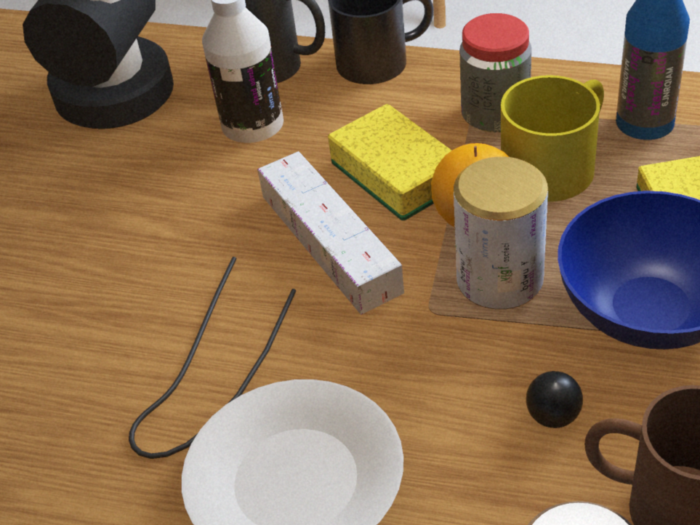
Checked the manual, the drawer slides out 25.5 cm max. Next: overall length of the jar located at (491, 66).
11.1 cm

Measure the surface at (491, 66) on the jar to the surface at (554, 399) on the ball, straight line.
35.9 cm

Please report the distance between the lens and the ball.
81 cm

